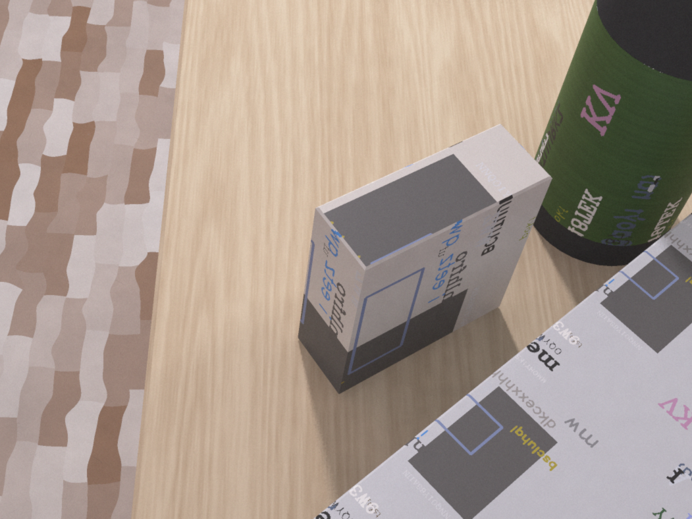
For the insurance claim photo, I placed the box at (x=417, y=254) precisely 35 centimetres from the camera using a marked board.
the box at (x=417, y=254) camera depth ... 35 centimetres
